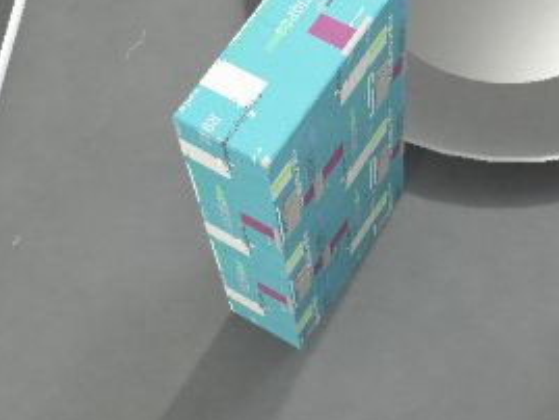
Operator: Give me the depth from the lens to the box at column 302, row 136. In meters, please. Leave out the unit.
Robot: 0.387
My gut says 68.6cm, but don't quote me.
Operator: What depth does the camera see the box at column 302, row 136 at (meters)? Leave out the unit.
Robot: 0.387
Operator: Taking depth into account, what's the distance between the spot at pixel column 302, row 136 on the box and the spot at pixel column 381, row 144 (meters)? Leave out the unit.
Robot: 0.094
